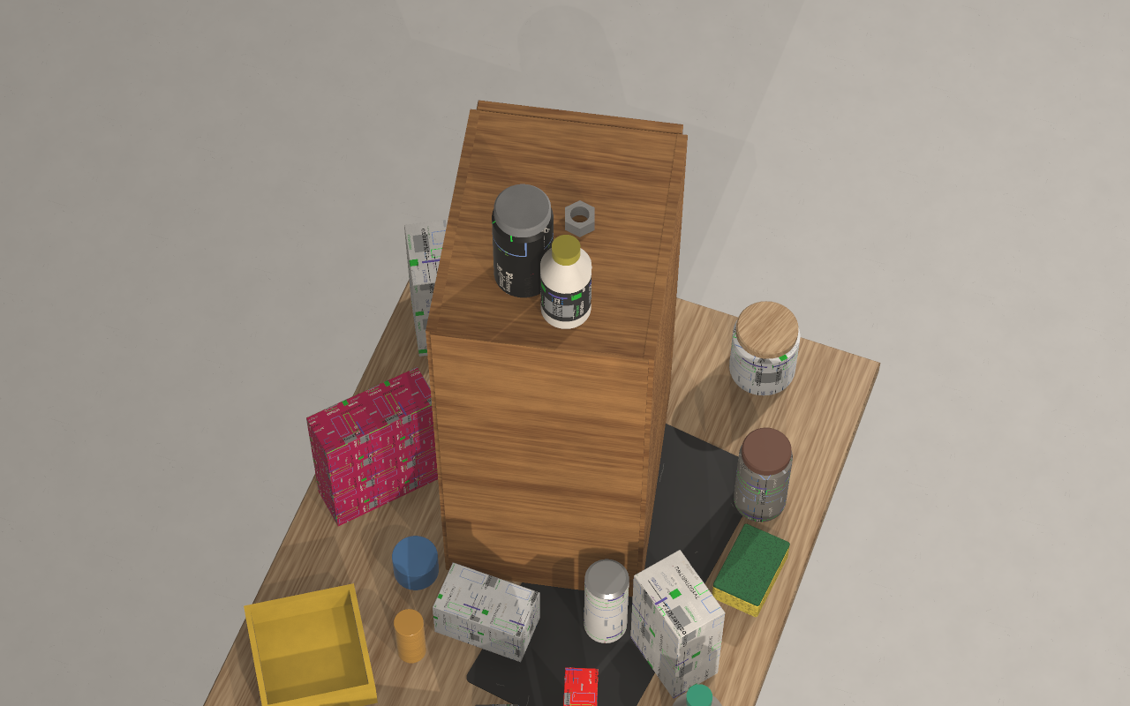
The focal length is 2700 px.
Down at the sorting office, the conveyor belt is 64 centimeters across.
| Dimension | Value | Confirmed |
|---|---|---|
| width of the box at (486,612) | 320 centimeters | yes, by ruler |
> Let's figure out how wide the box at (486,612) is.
That 320 centimeters doesn't fit this picture. I'd estimate 12 centimeters.
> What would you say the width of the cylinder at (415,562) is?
6 centimeters
